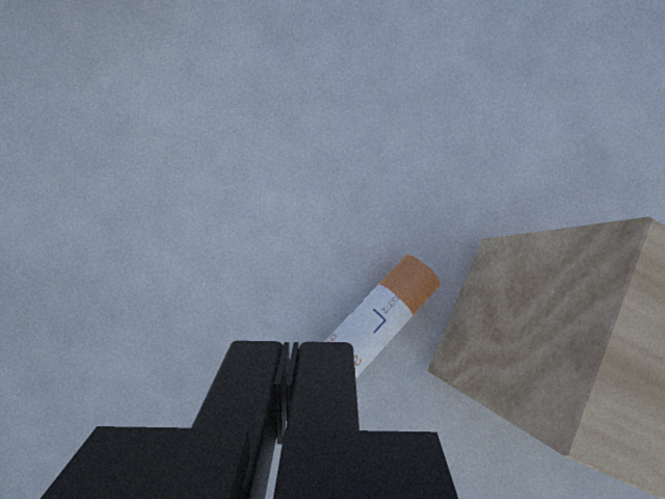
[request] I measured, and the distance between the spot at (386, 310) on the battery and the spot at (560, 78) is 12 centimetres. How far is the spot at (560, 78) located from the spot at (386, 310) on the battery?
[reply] 12 centimetres
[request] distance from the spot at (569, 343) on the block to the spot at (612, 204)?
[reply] 10.1 centimetres
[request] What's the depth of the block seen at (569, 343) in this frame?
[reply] 8.7 centimetres
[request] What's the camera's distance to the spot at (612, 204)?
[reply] 15.7 centimetres
